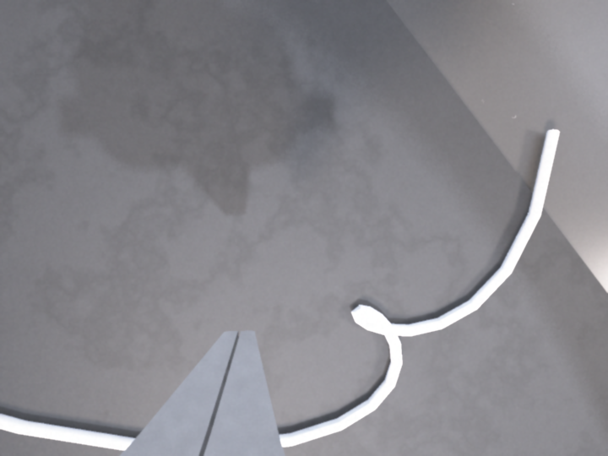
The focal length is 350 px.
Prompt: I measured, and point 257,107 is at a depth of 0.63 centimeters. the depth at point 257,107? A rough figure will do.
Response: That 0.63 centimeters doesn't fit this picture. I'd estimate 19 centimeters.

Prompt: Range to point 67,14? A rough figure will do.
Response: 18 centimeters

